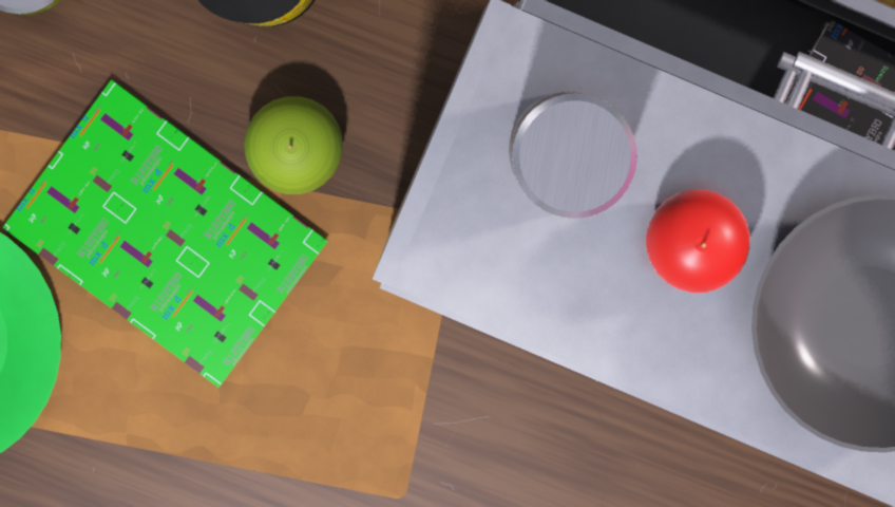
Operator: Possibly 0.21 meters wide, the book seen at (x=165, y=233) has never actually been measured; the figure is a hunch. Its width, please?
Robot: Around 0.15 meters
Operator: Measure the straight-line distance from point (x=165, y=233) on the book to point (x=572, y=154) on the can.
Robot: Around 0.6 meters
